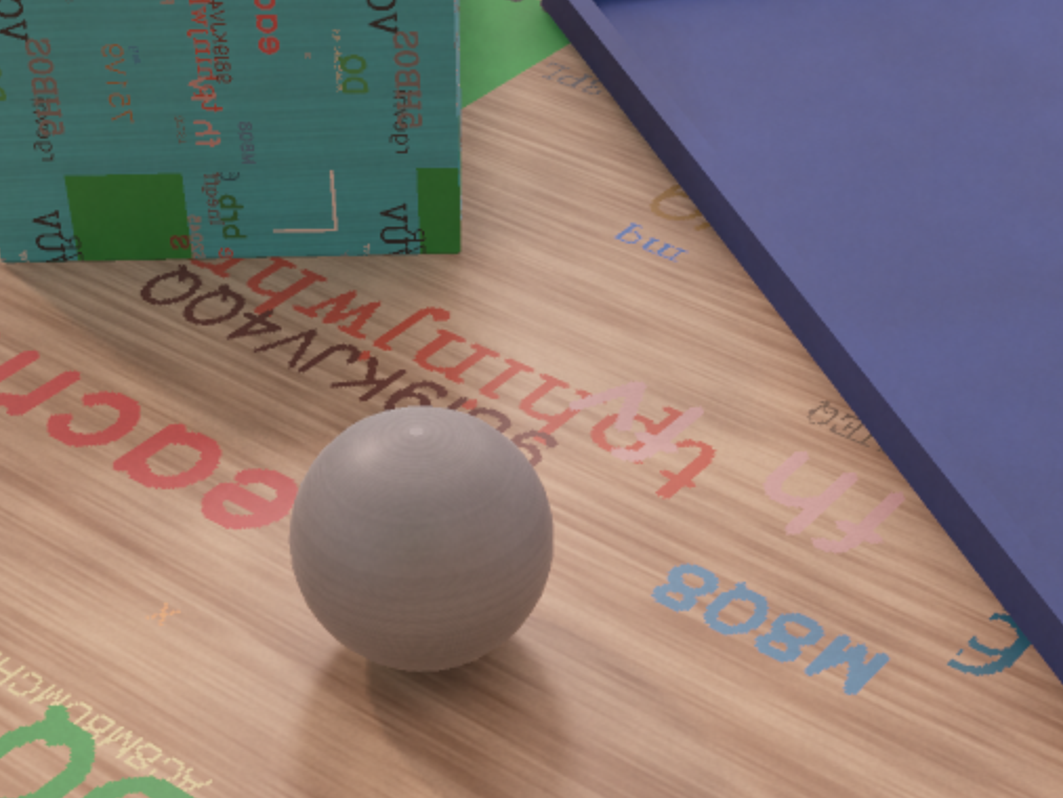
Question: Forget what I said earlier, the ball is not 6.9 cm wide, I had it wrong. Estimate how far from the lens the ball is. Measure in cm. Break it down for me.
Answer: Real span ≈ 4.1 cm
Opposite edges: (290, 538), (553, 538)
Apparent span = 553 - 290 = 263 px
Focal length ≈ 2150 px
Depth = focal length * real span / apparent span = 2150 * 4.1 / 263 = 33.5 cm
